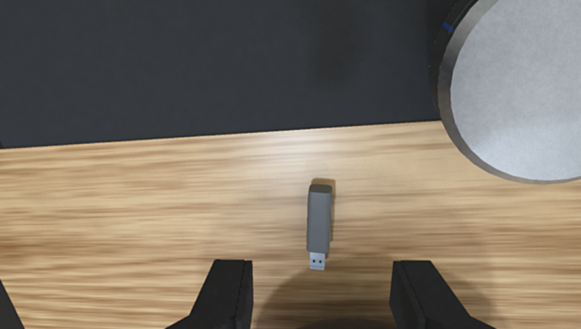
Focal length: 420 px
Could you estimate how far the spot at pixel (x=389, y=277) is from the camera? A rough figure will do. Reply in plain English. The camera is separated from the spot at pixel (x=389, y=277) by 24 cm.
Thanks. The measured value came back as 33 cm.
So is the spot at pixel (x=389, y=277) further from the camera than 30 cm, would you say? yes
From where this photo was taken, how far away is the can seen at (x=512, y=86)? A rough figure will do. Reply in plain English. In camera coordinates, the can seen at (x=512, y=86) has a depth of 21 cm.
